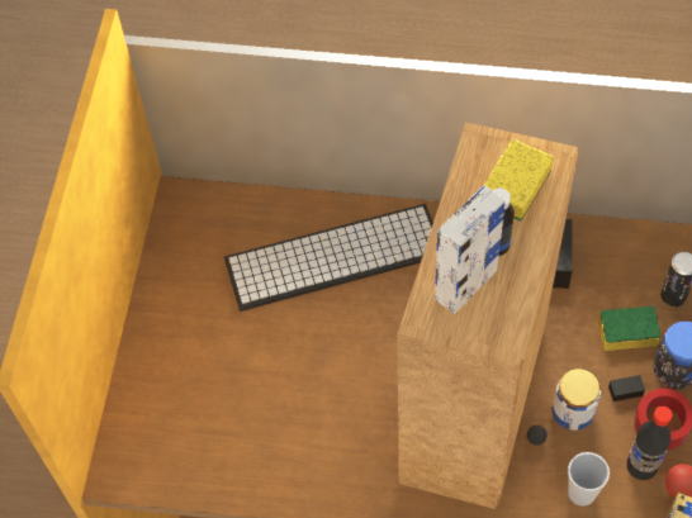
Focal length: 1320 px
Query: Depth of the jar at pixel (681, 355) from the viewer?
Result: 8 ft
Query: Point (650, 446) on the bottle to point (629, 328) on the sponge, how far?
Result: 1 ft
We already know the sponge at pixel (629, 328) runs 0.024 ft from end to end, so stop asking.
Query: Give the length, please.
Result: 0.024 ft can't be right. It looks like about 0.4 ft.
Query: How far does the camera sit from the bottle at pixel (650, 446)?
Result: 7.7 ft
